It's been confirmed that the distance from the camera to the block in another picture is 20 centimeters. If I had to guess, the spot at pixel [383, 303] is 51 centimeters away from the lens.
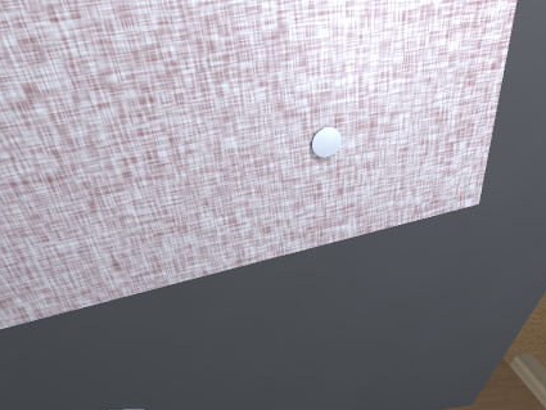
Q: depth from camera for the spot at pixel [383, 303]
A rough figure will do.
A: 42 centimeters.
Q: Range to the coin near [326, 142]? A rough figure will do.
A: 32 centimeters.
